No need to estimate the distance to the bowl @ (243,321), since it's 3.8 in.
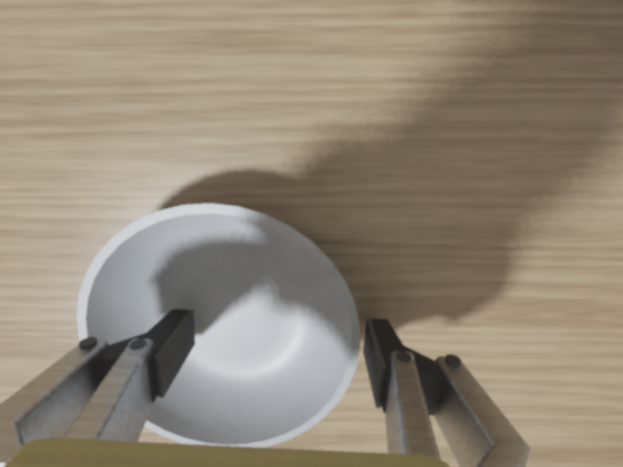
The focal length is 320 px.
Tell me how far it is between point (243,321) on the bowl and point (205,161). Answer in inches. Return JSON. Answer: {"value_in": 1.9}
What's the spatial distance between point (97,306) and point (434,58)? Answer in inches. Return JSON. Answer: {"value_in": 4.2}
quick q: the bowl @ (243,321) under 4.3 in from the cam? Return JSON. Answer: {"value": true}
